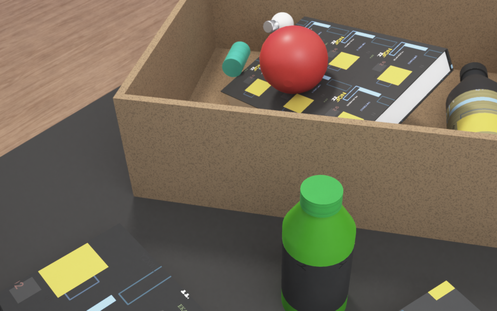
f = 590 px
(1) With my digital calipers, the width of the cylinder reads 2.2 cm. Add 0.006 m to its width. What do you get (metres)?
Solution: 0.028 m.
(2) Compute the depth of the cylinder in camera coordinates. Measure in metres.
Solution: 0.657 m.
